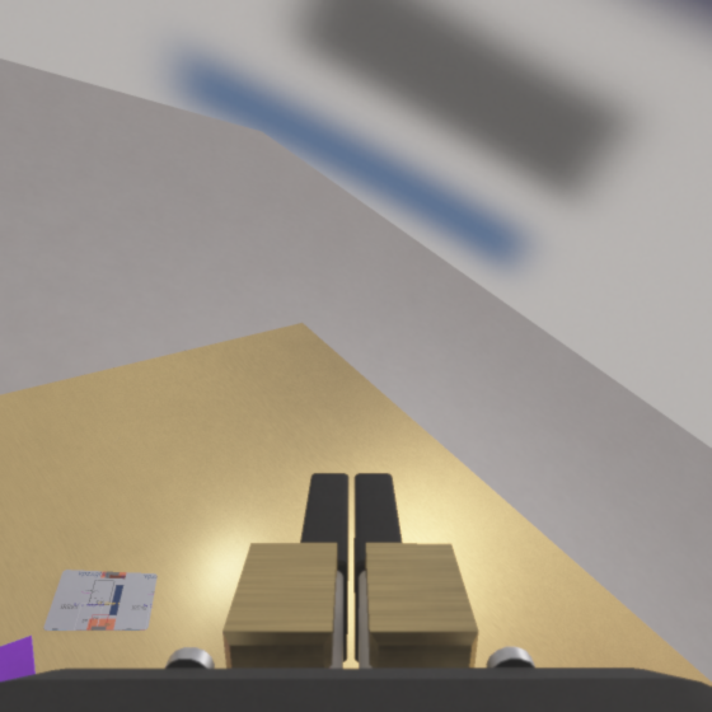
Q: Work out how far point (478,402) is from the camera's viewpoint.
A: 2502 mm
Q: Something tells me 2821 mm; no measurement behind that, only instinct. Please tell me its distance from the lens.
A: 2502 mm
